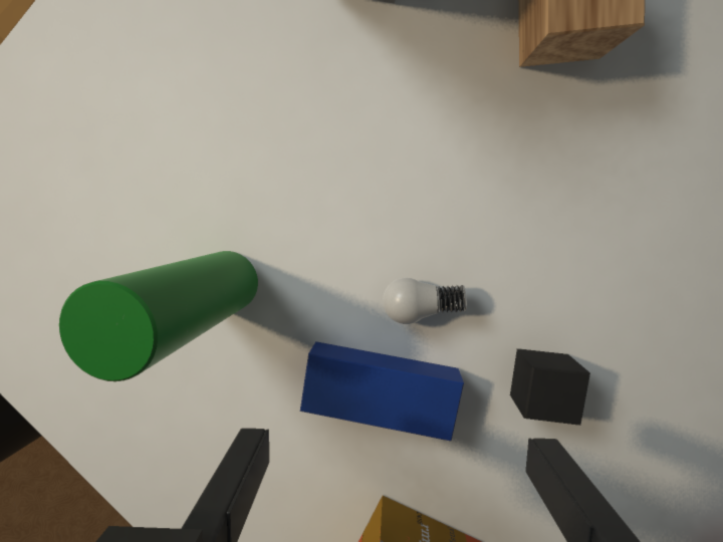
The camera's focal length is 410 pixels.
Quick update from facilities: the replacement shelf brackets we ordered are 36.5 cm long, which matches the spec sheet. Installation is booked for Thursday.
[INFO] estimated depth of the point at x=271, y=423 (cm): 20.1
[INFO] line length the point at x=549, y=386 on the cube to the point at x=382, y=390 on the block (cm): 6.8
